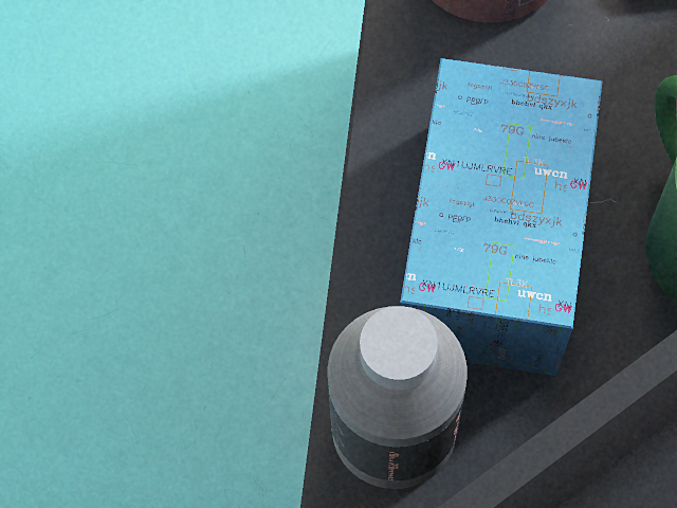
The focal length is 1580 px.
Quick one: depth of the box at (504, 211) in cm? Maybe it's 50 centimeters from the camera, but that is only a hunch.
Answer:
68.6
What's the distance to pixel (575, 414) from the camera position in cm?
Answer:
59.3
